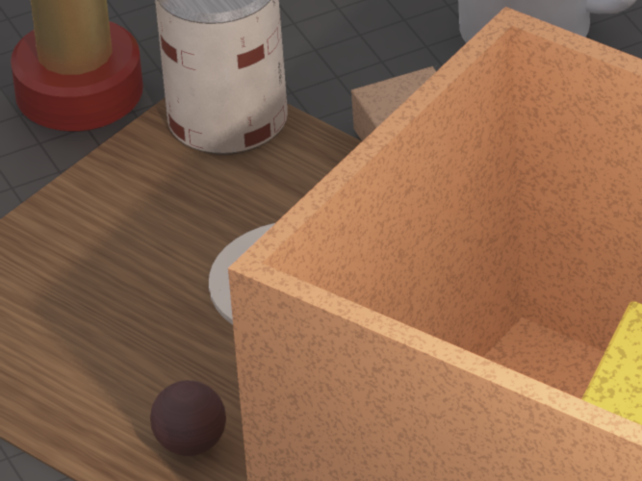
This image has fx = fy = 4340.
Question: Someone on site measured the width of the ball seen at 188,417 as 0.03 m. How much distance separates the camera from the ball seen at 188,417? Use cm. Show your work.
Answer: True size = 3.0 cm, as given
Edge pixels: (161, 444), (214, 392)
Size in the image = √((214 - 161)² + (444 - 392)²) = 74 px
Distance from the camera = focal length · true size / size in the image = 4340 · 3.0 / 74 = 175.9 cm
